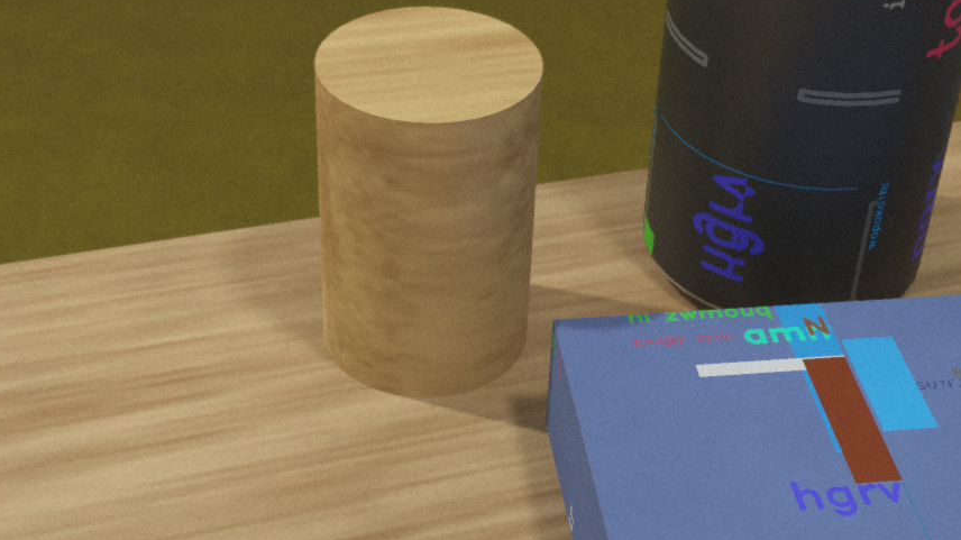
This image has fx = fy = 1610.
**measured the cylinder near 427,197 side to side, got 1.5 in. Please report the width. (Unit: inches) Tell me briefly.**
1.5 in wide.

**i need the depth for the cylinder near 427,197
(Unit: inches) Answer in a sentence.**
The depth is 10.6 in.

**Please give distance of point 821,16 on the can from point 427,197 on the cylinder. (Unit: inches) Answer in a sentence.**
It comes to 2.9 in.

